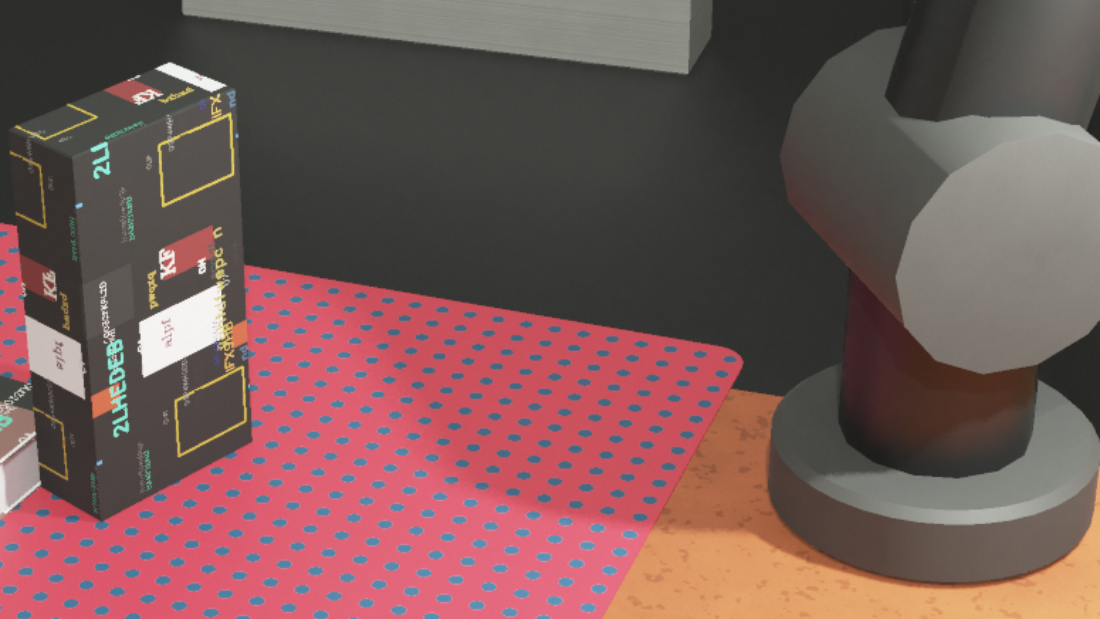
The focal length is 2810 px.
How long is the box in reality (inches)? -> 6.9
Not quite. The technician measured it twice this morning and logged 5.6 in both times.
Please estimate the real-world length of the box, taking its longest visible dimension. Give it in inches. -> 5.6
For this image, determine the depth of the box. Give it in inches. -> 36.4
